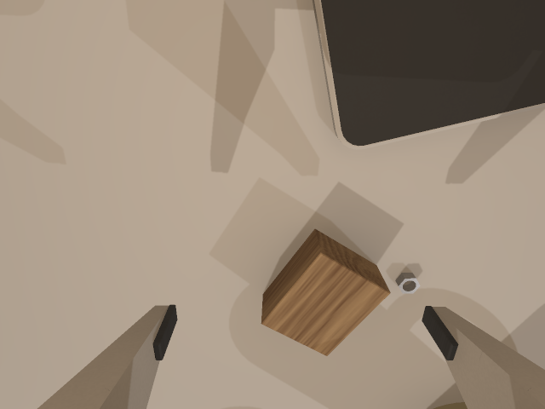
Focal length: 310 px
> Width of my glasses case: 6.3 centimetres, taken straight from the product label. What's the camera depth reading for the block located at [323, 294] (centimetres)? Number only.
14.1
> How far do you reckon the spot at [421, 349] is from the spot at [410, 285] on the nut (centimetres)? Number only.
5.1
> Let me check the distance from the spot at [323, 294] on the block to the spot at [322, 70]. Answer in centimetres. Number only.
9.6
